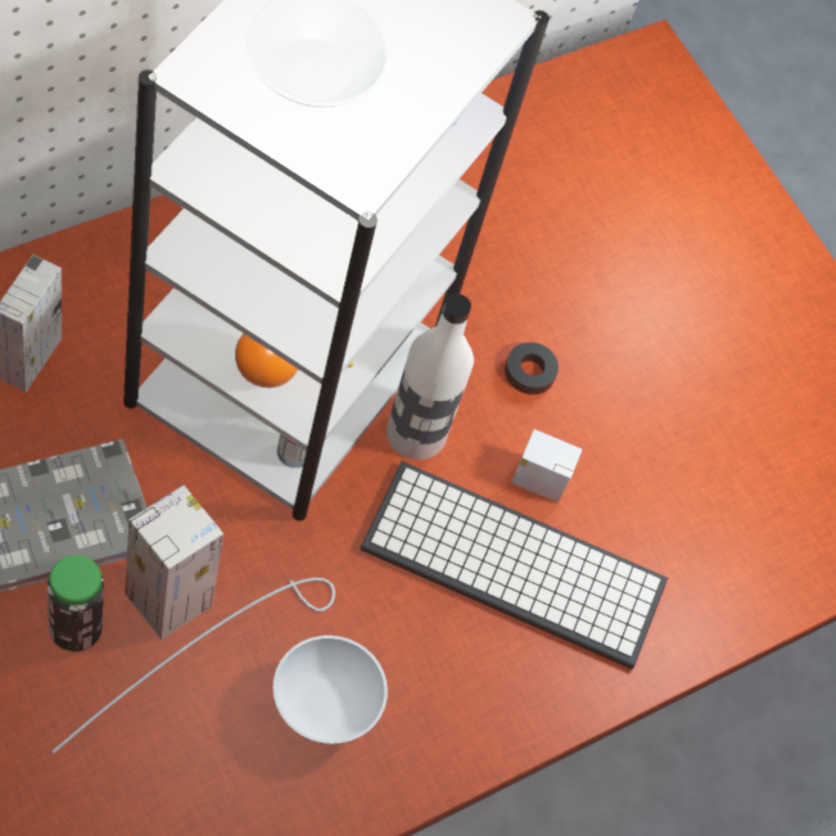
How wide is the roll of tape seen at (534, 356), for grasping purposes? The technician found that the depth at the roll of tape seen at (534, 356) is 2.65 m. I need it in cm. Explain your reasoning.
Depth = 265.0 cm (your figure)
Endpoints: (509, 357), (554, 379)
Size in the image = √((554 - 509)² + (379 - 357)²) = 50 px
Focal length ≈ 1950 px
True size = depth · size in the image / focal length = 265.0 · 50 / 1950 = 6.8 cm
